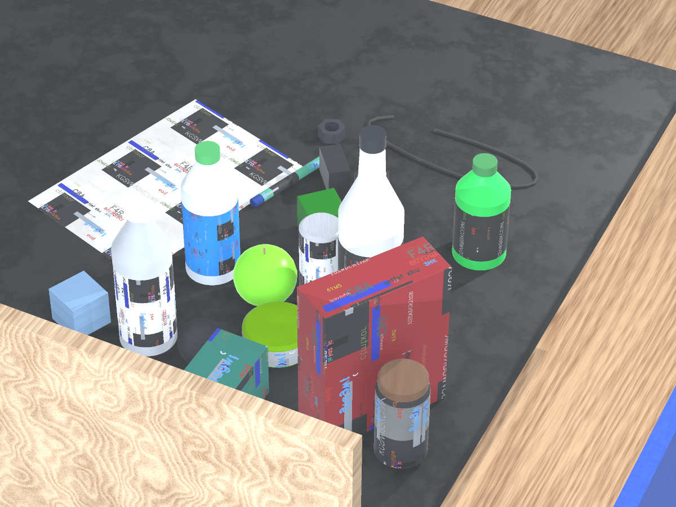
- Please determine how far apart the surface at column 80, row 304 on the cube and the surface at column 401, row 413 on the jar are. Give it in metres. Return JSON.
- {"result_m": 0.44}
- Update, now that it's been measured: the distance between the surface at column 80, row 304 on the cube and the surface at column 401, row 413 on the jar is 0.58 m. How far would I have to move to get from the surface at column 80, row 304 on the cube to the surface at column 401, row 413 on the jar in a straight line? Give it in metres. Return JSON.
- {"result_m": 0.58}
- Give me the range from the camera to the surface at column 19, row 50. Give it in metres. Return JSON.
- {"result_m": 3.83}
